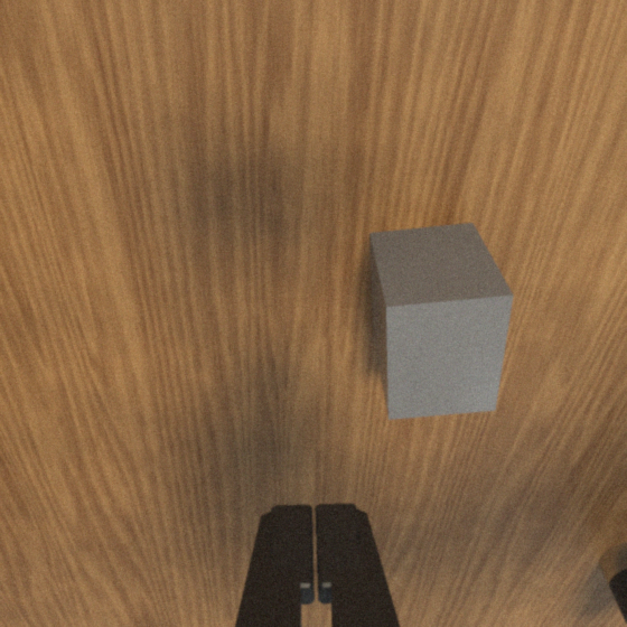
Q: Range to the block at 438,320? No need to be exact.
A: approximately 7 in
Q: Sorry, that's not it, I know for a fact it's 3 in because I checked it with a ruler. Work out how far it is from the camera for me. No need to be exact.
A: 3 in
